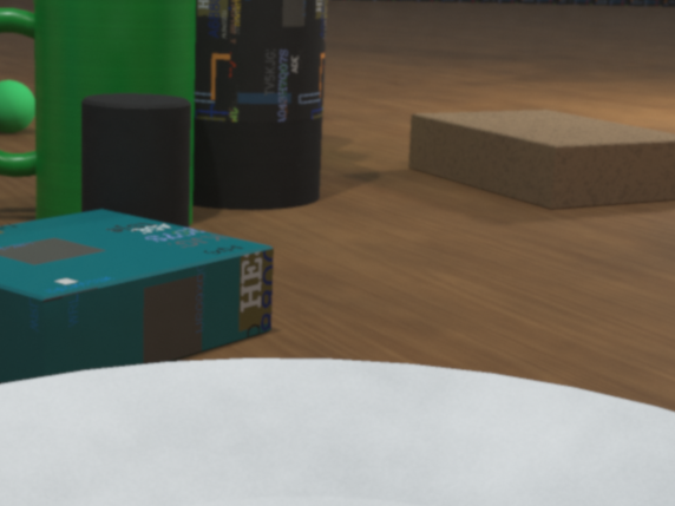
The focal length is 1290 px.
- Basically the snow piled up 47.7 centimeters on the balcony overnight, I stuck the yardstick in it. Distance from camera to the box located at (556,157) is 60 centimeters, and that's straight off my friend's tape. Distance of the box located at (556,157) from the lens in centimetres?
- 60 cm
